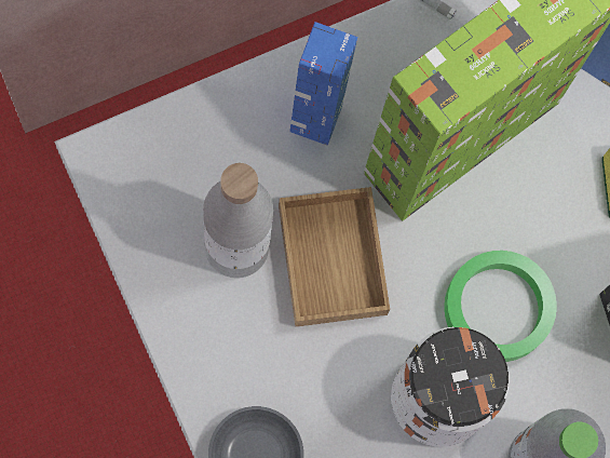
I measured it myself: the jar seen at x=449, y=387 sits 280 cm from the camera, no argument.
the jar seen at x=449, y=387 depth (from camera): 280 cm
